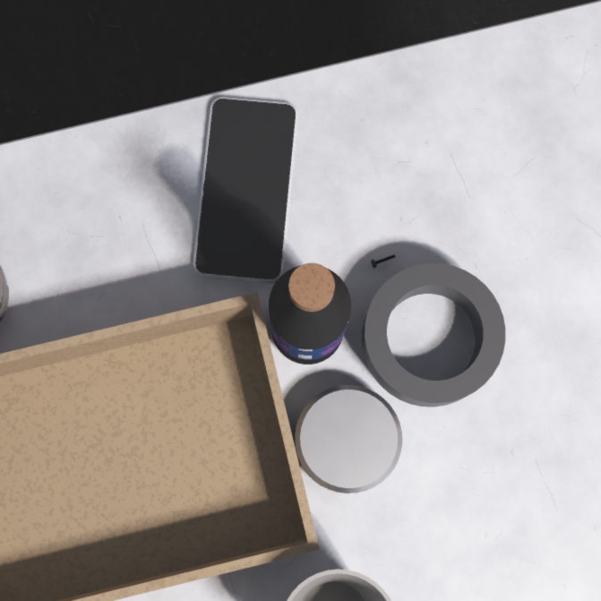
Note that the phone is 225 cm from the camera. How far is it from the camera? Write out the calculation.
Distance from the camera ~ 225.0 cm (given)
So the depth is 225.0 cm.
